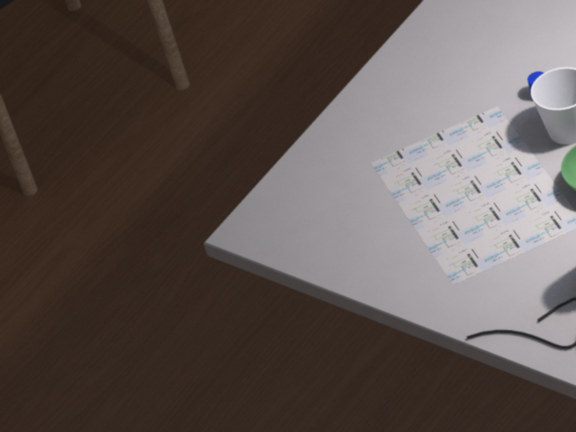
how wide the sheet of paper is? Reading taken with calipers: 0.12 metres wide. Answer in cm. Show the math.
Physical size ≈ 12.0 cm (your figure)
So the width is 12.0 cm.
